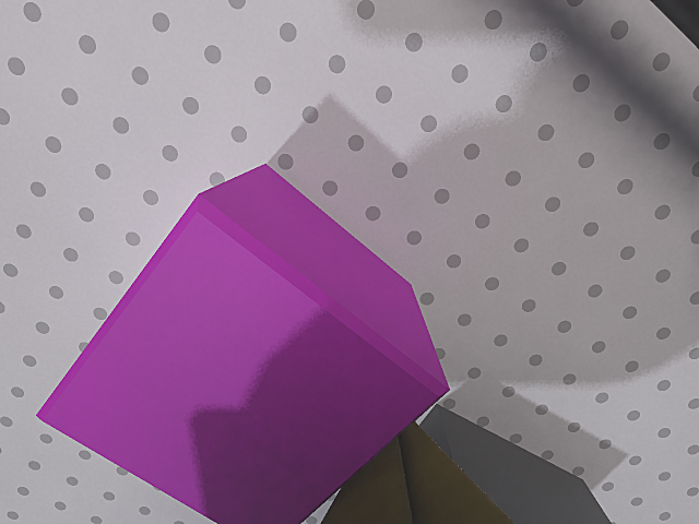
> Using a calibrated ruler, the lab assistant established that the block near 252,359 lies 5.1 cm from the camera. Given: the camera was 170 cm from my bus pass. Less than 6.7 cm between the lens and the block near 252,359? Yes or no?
yes
